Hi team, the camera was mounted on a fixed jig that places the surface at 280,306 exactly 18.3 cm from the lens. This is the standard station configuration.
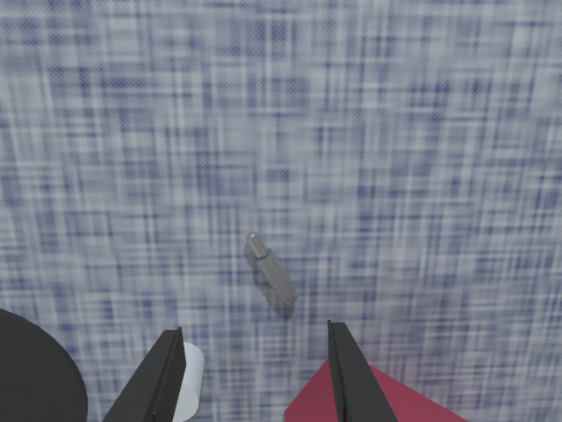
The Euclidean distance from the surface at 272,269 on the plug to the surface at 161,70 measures 7.3 cm.
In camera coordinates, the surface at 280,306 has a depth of 18.3 cm.
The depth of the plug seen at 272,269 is 17 cm.
